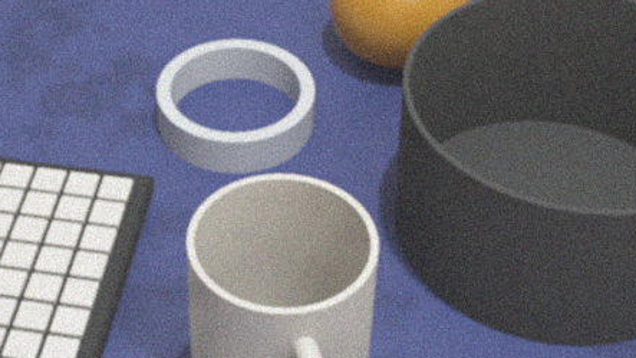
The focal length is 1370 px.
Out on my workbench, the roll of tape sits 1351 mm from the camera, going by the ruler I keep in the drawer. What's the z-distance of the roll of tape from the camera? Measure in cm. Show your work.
Distance from the camera = 135.1 cm (as stated)
No estimate is needed, so the answer is 135.1 cm.
